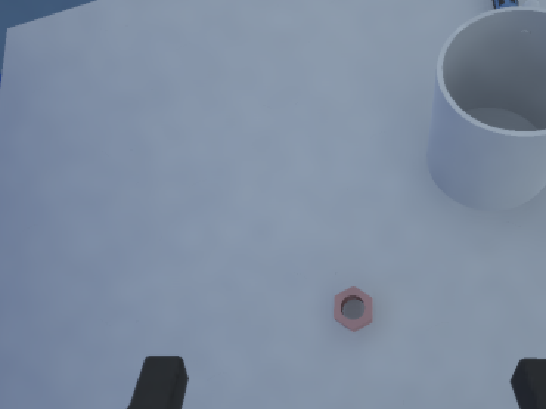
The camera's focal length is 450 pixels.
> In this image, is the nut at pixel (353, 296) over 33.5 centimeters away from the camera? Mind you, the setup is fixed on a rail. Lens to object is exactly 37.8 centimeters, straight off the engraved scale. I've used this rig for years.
Yes
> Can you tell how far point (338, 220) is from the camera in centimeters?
42.2
